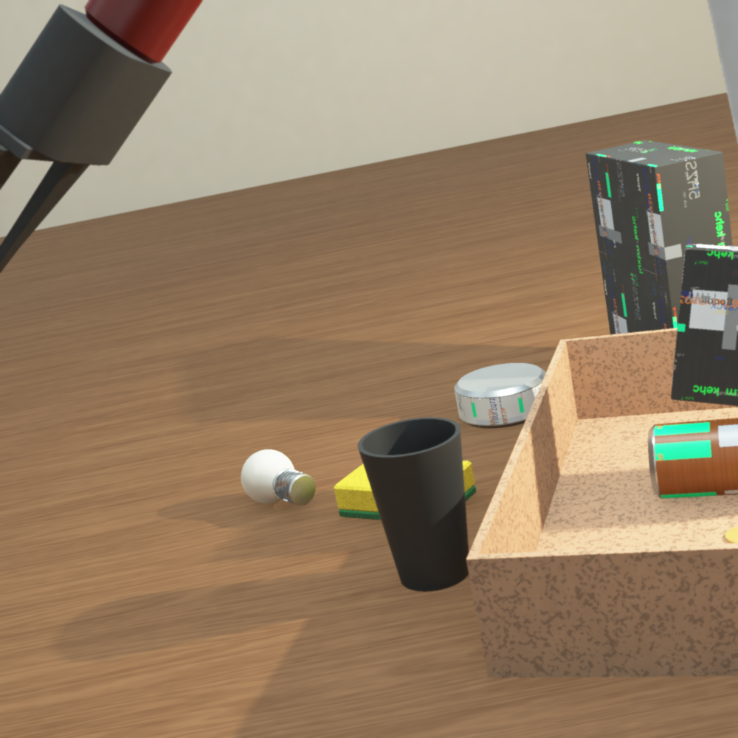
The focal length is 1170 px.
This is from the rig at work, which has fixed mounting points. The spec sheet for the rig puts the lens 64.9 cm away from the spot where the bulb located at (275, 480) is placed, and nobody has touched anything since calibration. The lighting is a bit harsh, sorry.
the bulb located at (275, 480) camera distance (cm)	64.9
